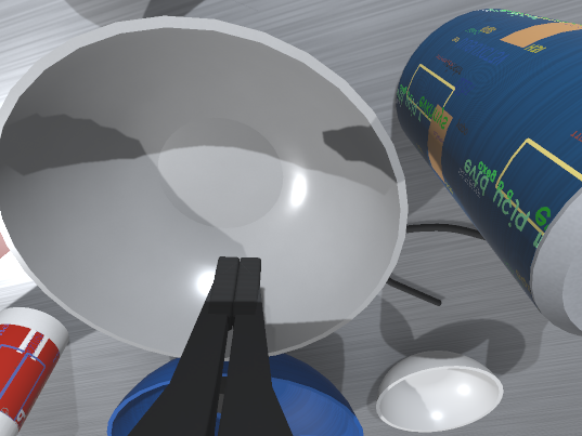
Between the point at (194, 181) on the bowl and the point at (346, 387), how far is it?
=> As the crow flies, the point at (194, 181) on the bowl to the point at (346, 387) is 233 mm.
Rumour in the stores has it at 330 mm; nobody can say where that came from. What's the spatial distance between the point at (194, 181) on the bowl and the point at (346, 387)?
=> The segment joining the point at (194, 181) on the bowl and the point at (346, 387) has a length of 233 mm.
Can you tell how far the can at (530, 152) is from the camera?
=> The camera is separated from the can at (530, 152) by 87 mm.
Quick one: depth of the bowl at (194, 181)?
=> The z-distance from the camera to the bowl at (194, 181) is 196 mm.
